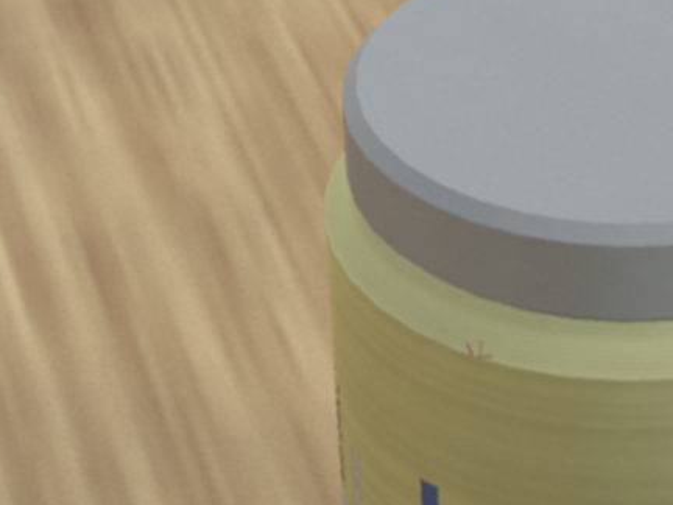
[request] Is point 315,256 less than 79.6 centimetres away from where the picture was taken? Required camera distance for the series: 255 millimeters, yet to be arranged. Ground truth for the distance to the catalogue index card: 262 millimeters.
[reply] Yep.
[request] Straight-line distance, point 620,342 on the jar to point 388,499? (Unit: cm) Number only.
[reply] 4.9
